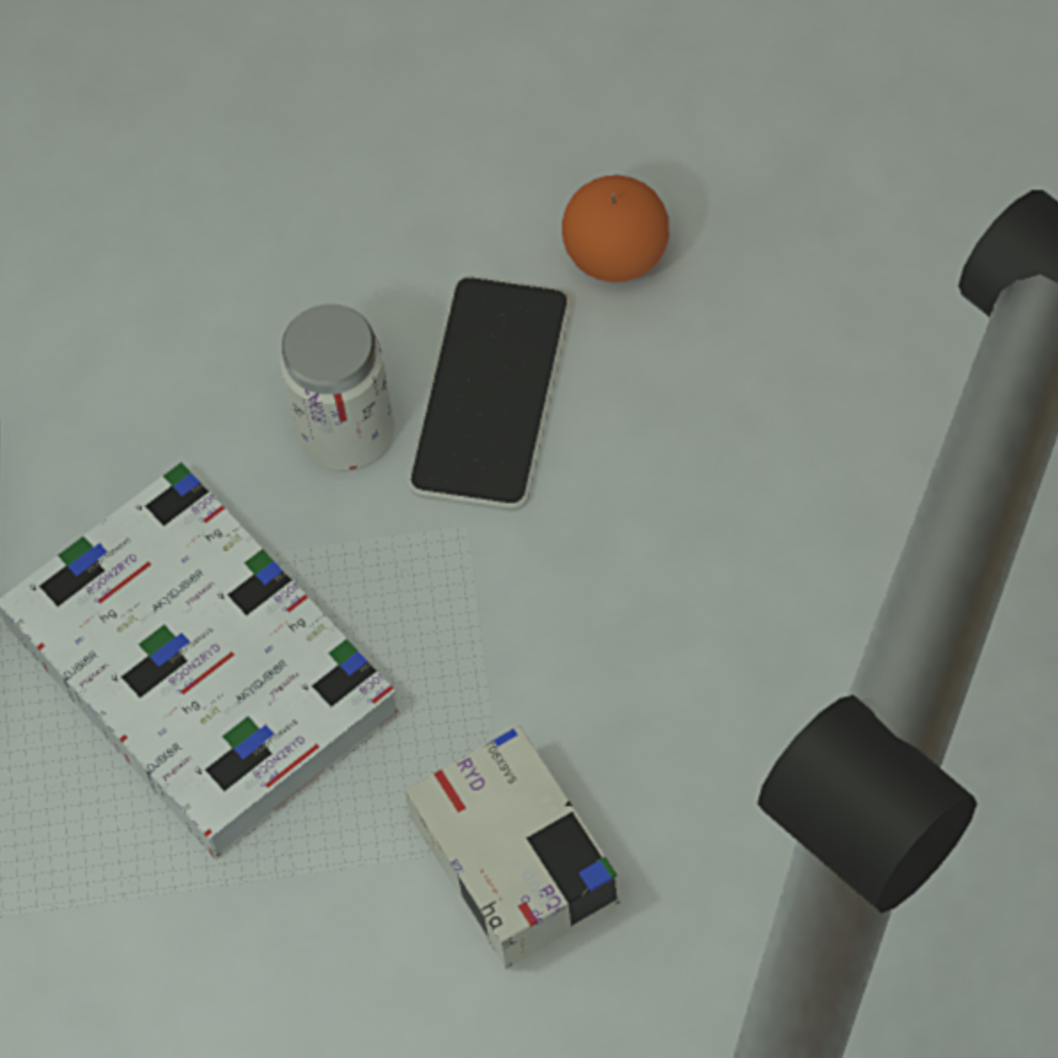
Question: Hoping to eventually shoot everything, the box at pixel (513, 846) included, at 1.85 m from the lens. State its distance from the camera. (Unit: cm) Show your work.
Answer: Real span ≈ 12.0 cm
Endpoints: (459, 759), (568, 932)
Apparent span = sqrt((568 - 459)^2 + (932 - 759)^2) = 204 px
Focal length ≈ 4160 px
Depth = focal length * real span / apparent span = 4160 * 12.0 / 204 = 244.7 cm
